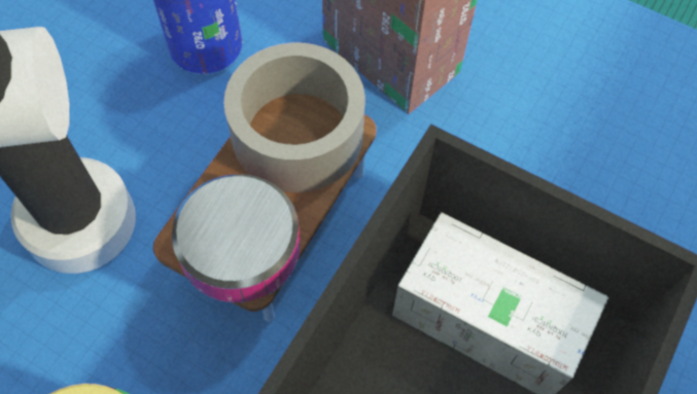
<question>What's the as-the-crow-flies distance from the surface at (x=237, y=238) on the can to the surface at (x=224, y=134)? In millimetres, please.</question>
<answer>175 mm</answer>
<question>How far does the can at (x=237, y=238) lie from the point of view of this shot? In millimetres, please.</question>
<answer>514 mm</answer>
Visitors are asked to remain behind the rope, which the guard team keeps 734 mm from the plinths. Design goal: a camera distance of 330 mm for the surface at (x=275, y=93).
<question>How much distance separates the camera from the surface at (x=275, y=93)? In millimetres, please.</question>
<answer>601 mm</answer>
